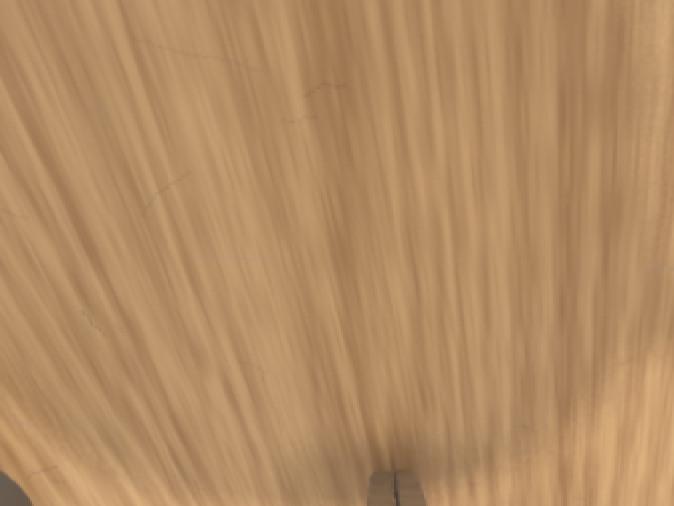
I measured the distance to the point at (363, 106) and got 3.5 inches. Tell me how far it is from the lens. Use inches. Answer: 3.5 inches
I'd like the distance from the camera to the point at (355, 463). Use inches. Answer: Around 4.9 inches
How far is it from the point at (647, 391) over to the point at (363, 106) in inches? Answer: Around 2.3 inches
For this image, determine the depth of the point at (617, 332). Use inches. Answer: Around 4.3 inches
